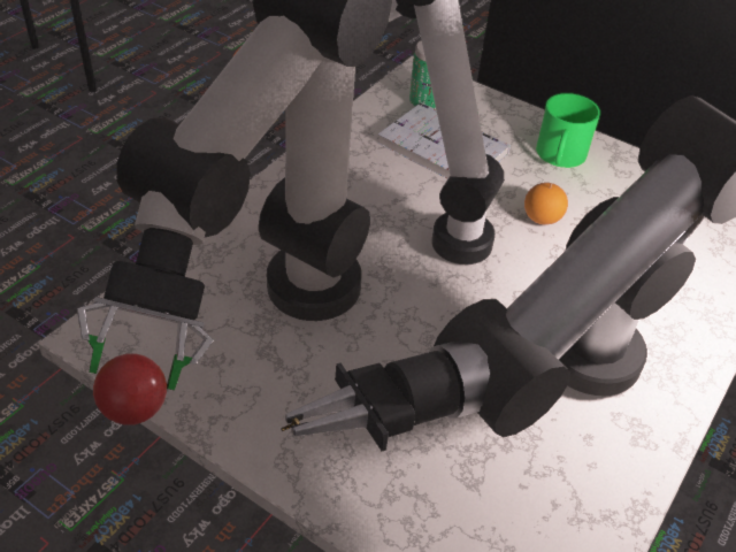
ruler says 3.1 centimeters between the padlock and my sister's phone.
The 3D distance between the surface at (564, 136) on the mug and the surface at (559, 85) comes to 59.9 centimeters.
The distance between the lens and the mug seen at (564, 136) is 139.2 centimeters.
